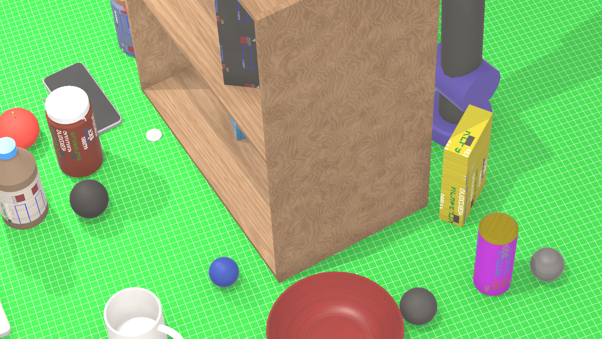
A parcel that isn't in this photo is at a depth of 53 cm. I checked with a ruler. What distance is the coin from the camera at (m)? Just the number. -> 2.24
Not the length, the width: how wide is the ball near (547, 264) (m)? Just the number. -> 0.05
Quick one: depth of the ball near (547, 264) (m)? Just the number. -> 2.03
